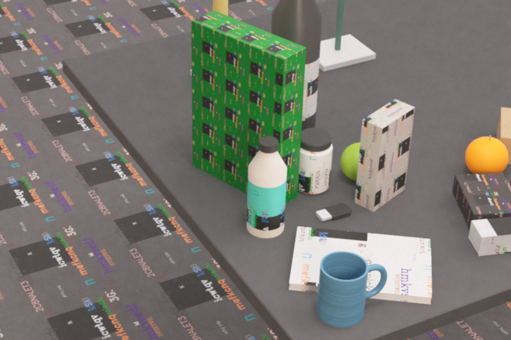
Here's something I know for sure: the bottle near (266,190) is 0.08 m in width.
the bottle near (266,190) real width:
0.08 m
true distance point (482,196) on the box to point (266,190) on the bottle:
0.5 m
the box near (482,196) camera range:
2.39 m
